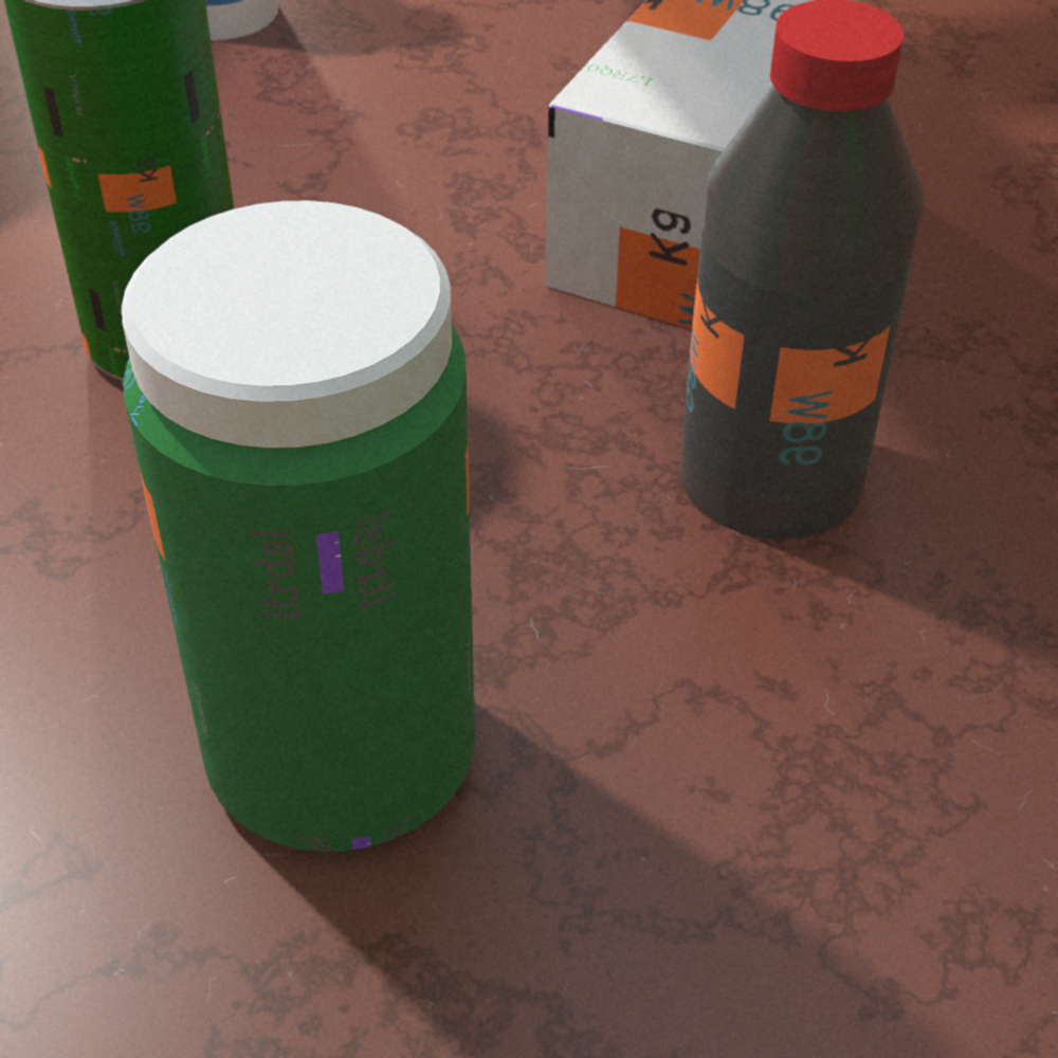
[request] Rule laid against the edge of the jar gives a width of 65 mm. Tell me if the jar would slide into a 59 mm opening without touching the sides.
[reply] No
